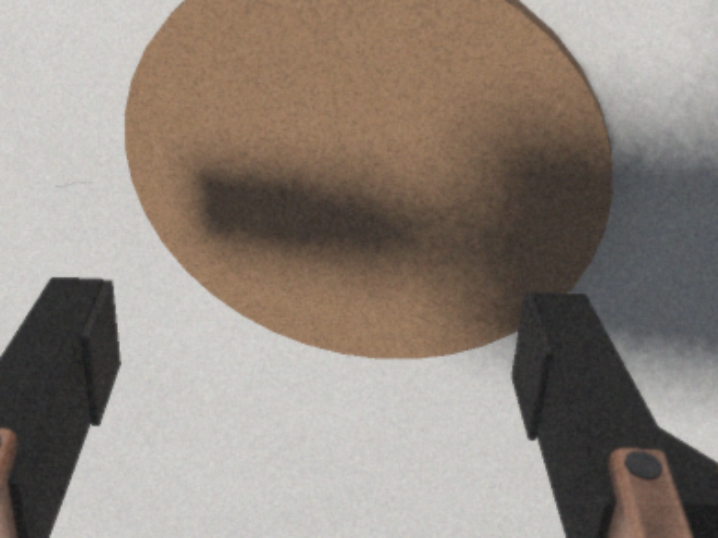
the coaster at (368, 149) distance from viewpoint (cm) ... 17.6
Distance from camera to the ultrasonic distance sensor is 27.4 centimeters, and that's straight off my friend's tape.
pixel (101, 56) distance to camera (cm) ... 17.8
